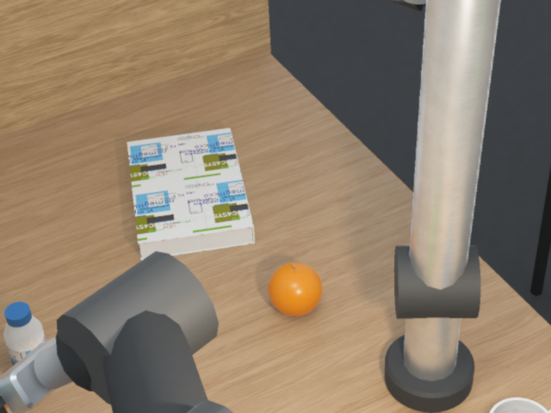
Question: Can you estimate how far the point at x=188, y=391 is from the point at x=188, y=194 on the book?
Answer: Around 696 millimetres.

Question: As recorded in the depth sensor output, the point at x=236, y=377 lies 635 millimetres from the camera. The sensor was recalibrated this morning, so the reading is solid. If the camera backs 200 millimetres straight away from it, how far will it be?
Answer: 835 millimetres.

